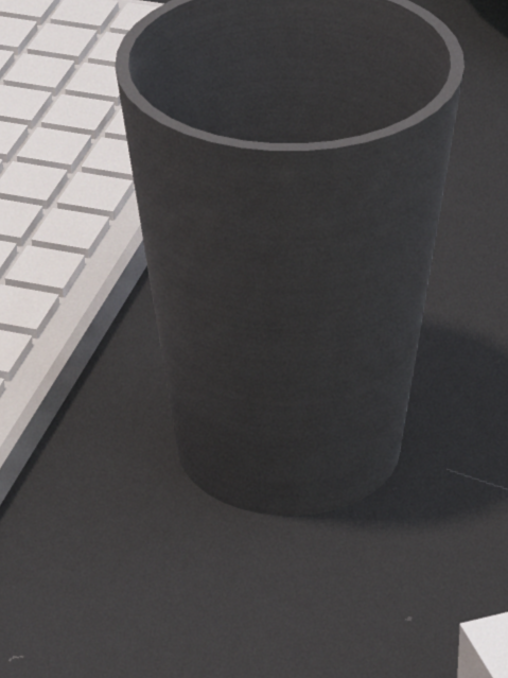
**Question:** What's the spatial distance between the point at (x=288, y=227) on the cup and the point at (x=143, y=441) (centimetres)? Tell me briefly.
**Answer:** 10.2 cm or so.

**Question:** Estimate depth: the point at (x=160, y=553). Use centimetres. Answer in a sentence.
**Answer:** It's roughly 65 cm from the lens.

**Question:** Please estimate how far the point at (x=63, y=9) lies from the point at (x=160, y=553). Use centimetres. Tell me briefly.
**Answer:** ~23.7 cm

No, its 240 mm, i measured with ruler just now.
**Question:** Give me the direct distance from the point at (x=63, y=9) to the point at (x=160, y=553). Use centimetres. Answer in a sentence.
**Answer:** The answer is 24 cm.

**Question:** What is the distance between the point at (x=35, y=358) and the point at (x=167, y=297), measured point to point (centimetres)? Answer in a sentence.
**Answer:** I get 6.6 cm.

